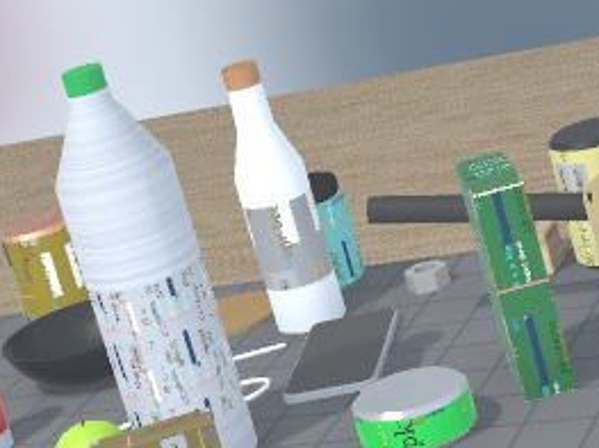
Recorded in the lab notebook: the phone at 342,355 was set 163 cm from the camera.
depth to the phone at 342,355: 163 cm.
